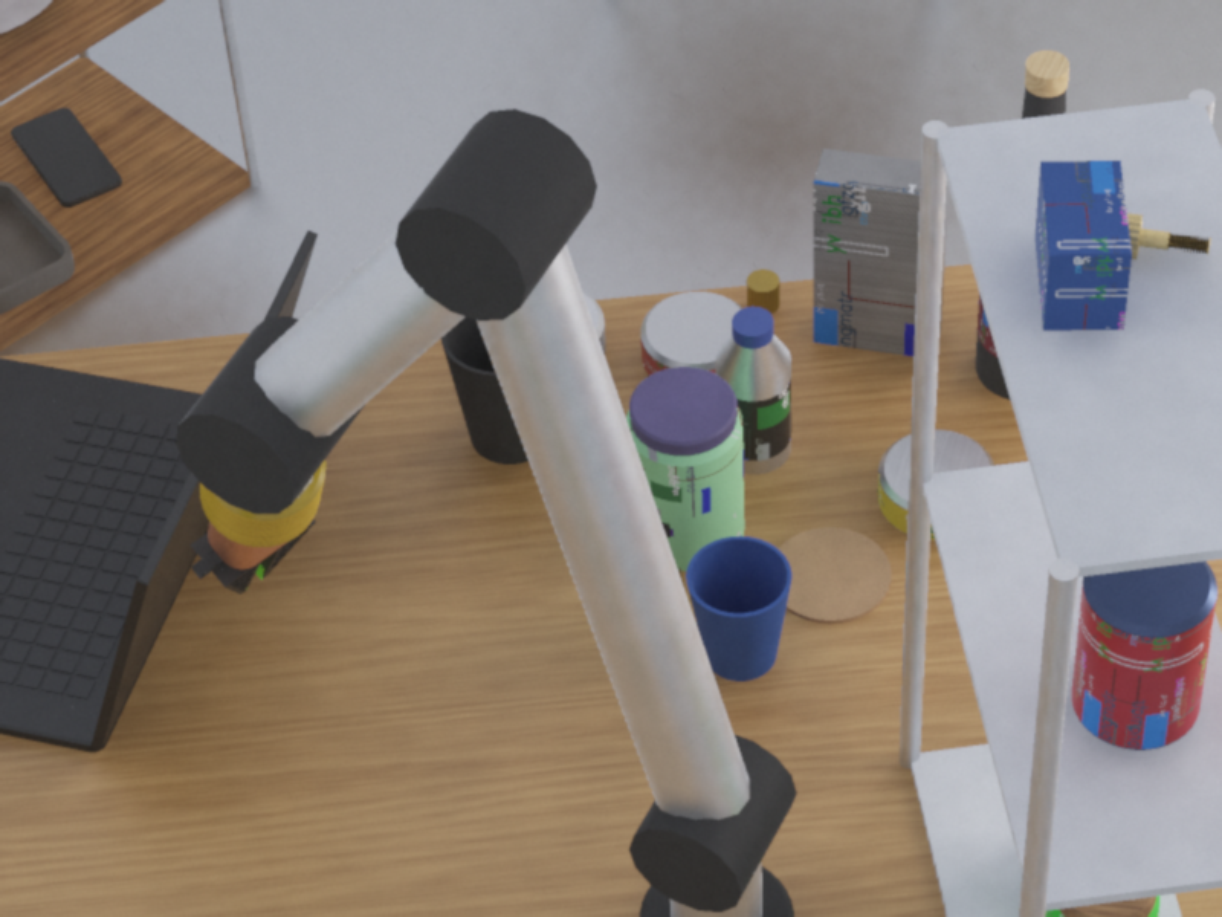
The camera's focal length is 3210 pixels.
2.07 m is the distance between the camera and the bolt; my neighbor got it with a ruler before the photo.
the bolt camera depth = 2.07 m
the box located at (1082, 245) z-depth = 2 m
